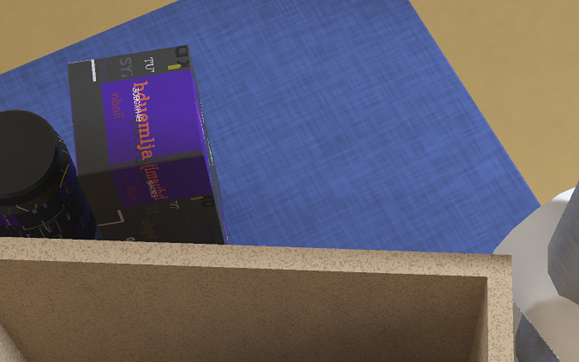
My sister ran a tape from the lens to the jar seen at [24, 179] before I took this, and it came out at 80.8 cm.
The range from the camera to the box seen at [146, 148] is 73 cm.
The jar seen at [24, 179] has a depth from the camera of 80.8 cm.
